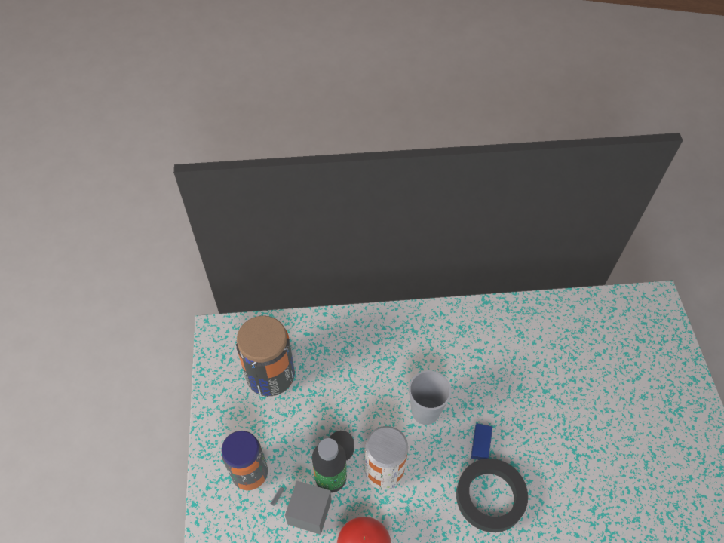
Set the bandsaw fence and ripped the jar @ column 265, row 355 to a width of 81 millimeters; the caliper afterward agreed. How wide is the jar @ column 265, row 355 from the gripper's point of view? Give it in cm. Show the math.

Physical span = 8.1 cm (from the question)
Answer: 8.1 cm
